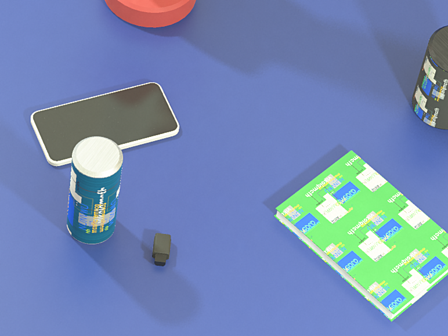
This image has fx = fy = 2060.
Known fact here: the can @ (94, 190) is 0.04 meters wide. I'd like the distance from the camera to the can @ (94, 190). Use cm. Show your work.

True span = 4.0 cm, as given
Edge pixels: (70, 187), (118, 192)
Apparent span = sqrt((118 - 70)**2 + (192 - 187)**2) = 48 px
Distance from the camera = focal length * true span / apparent span = 2060 * 4.0 / 48 = 171.7 cm
